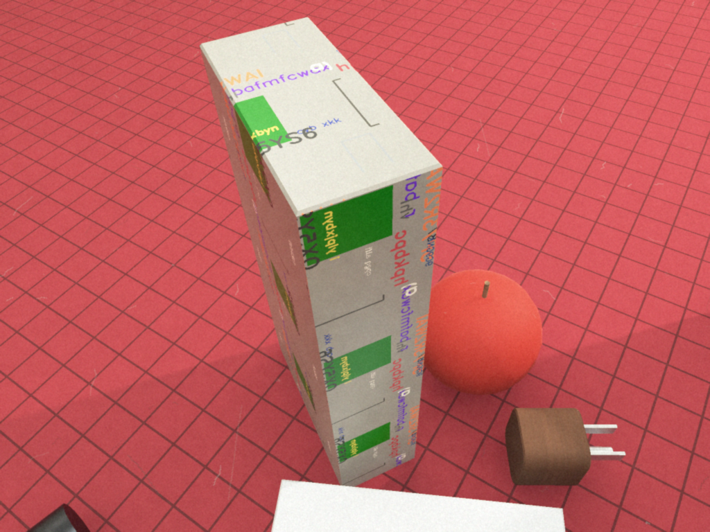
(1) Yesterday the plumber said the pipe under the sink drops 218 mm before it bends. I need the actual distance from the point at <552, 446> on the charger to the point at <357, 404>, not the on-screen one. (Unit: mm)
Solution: 96 mm
